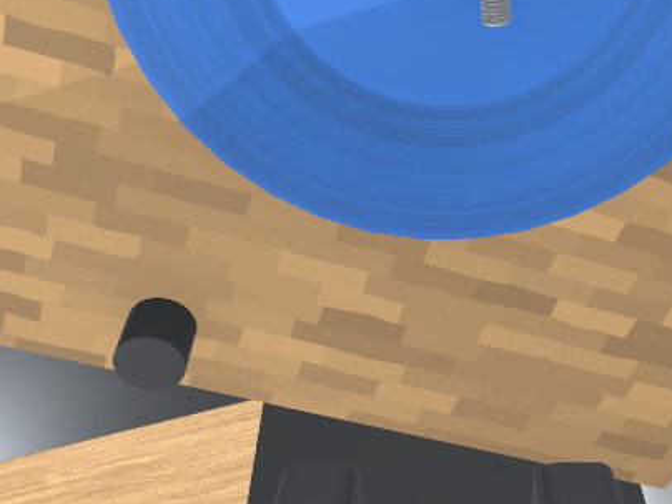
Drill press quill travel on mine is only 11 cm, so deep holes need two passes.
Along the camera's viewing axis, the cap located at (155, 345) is 37.9 cm out.
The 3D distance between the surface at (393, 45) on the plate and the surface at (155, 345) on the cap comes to 15.3 cm.
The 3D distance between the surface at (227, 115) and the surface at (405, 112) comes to 6.4 cm.
